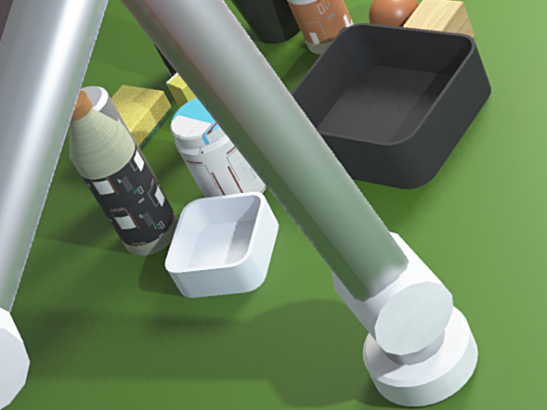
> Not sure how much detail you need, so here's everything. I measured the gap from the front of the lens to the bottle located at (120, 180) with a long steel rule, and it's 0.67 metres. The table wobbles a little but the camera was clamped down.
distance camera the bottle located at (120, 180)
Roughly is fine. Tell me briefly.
According to the information above, 0.67 metres.
